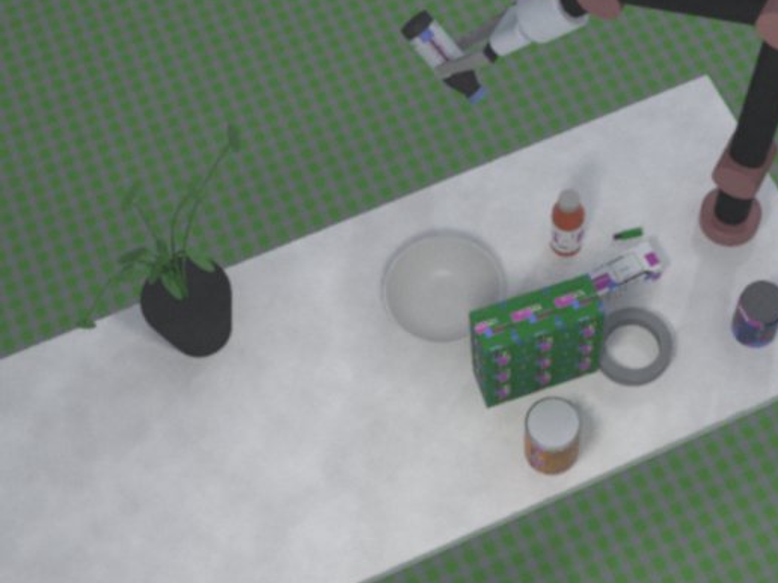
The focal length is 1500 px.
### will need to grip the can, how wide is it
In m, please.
About 0.07 metres

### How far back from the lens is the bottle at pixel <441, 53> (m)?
About 2.16 metres

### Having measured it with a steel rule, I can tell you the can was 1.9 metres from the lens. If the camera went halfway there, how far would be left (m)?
0.95 metres

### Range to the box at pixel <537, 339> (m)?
About 1.87 metres

